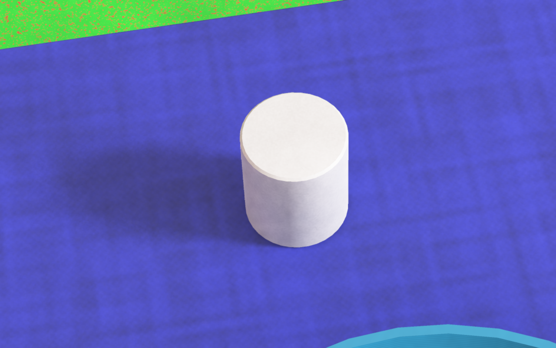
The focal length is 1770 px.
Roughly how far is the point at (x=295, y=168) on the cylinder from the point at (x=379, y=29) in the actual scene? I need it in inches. 3.9
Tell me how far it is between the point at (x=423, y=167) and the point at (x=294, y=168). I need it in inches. 2.5
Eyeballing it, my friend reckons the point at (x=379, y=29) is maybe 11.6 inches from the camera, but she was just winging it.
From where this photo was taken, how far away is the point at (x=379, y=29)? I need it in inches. 24.7
